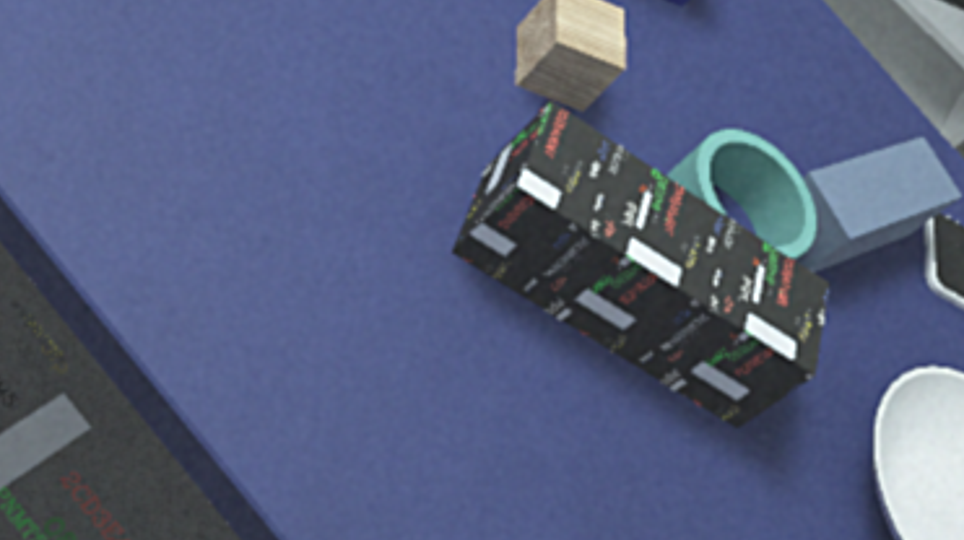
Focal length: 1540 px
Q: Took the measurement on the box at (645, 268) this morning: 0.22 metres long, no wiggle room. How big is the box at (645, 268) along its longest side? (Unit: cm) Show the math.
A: Physical span = 22.0 cm (your figure)
So the length is 22.0 cm.
